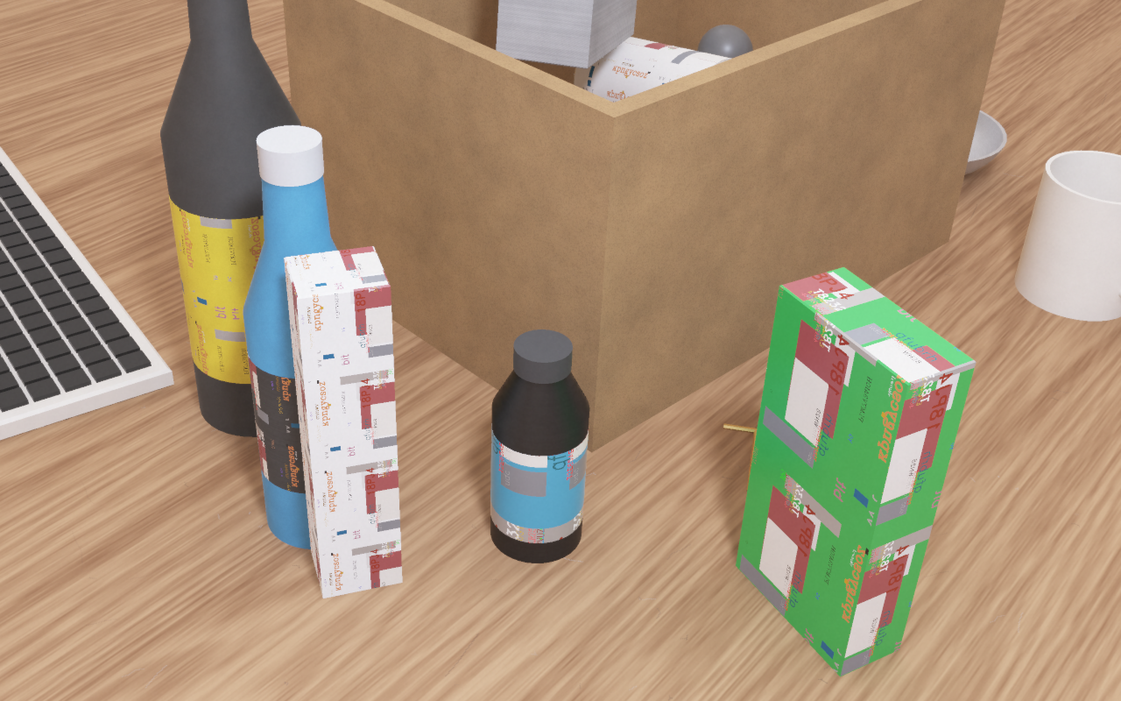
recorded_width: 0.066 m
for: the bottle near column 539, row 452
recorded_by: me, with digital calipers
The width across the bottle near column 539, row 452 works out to 0.066 m.
